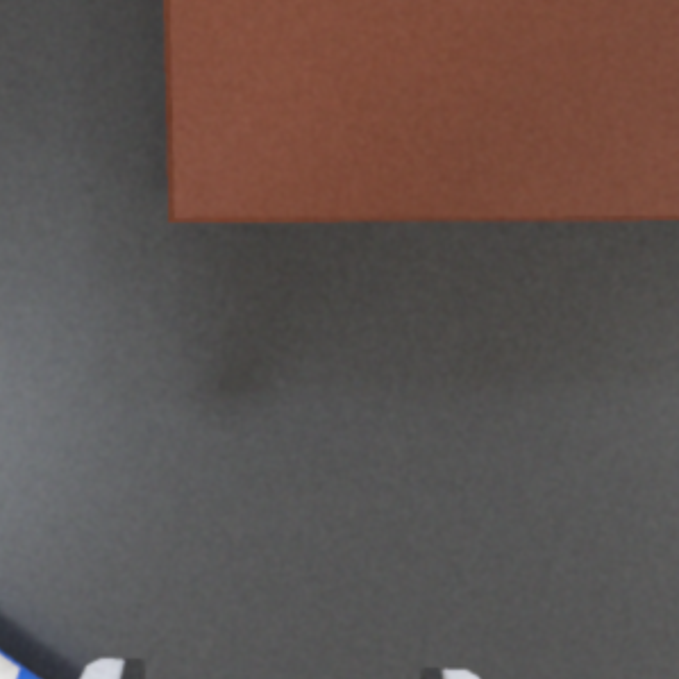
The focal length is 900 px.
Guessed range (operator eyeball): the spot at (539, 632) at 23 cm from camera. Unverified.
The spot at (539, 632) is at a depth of 17.3 cm.
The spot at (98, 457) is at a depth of 14.8 cm.
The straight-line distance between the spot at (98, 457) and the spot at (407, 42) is 8.3 cm.
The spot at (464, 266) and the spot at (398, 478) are 3.9 cm apart.
